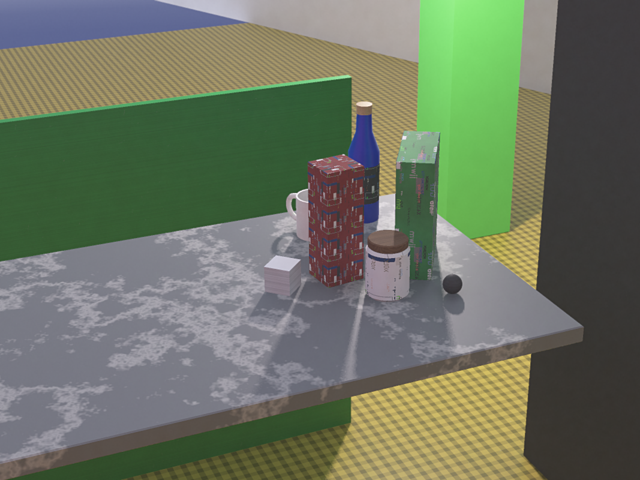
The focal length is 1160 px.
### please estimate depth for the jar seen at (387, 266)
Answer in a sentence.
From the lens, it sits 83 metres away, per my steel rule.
83 metres can't be right. It looks like about 1.91 metres.

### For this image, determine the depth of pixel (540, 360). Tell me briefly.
2.68 metres, roughly.

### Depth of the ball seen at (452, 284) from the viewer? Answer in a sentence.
It's roughly 1.95 metres from the lens.

